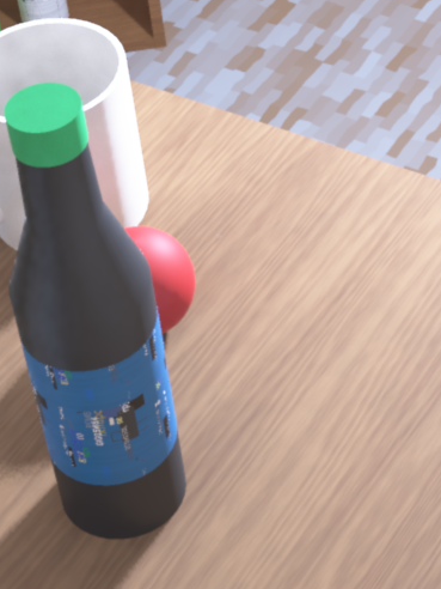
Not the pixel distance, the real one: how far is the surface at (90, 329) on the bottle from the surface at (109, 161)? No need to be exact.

around 22cm

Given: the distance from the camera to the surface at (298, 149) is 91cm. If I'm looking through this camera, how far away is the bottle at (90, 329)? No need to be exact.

around 65cm

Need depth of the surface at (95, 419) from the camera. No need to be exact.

around 69cm

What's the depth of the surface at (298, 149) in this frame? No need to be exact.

91cm

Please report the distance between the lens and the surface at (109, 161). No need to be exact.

around 84cm

